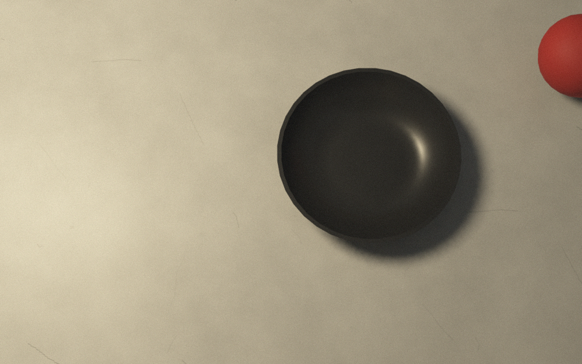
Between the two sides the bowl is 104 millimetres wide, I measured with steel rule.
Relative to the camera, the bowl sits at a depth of 560 millimetres.
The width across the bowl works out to 104 millimetres.
